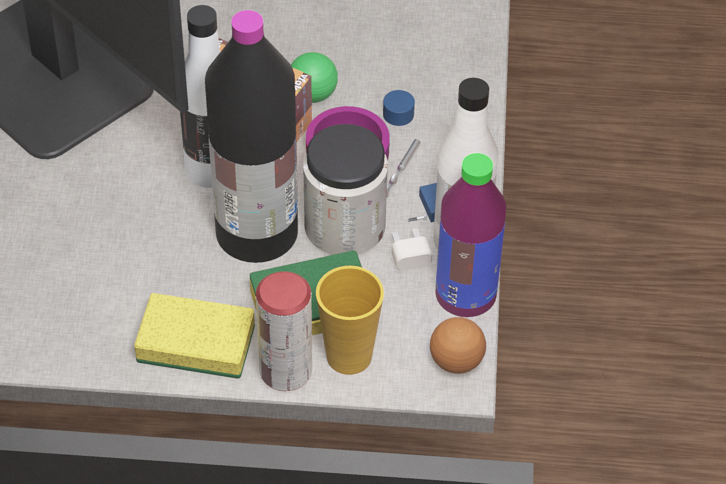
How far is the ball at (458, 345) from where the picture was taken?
1.92 m or so.
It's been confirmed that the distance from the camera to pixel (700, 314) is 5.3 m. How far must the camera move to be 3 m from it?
Going by the figure you gave, it's 2.3 m.
